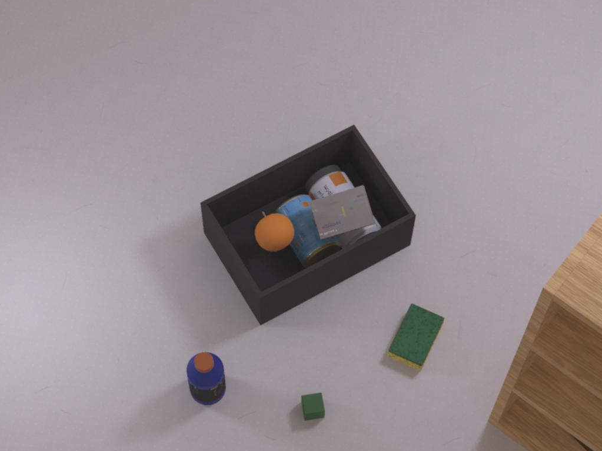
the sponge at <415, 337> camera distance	2.42 meters.
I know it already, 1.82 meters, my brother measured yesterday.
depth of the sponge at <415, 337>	1.82 meters.
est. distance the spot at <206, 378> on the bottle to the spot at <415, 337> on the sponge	0.27 meters.
